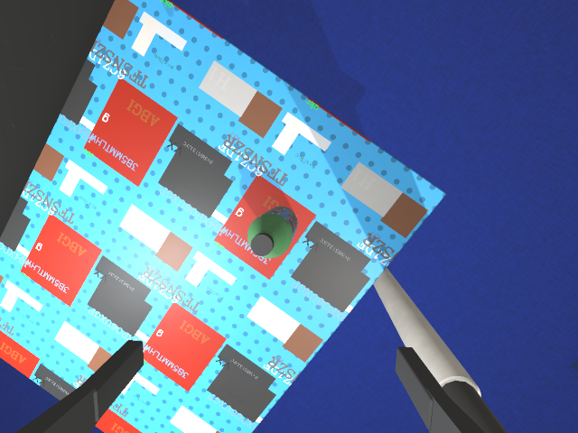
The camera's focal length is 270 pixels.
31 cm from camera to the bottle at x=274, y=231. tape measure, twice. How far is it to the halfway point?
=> 15.5 cm
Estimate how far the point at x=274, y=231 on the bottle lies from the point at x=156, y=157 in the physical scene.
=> 26.5 cm
